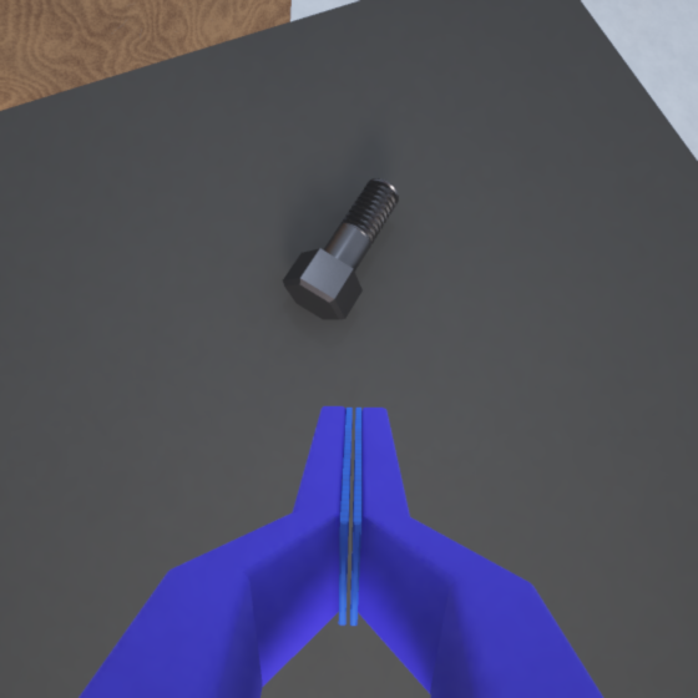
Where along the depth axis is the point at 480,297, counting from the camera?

0.242m

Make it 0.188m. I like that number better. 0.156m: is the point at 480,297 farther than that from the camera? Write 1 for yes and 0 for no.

1

